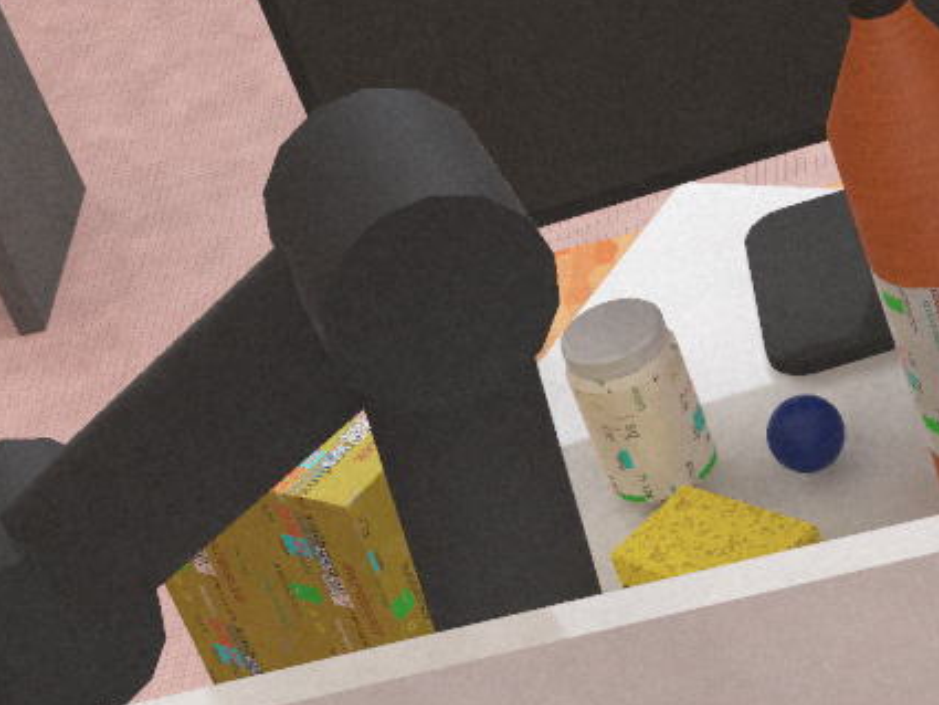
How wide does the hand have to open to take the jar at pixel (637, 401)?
My estimate is 0.06 metres.
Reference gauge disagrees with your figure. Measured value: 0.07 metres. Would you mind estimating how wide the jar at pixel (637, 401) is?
0.07 metres wide.
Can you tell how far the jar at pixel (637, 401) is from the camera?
The camera is 2.18 metres from the jar at pixel (637, 401).
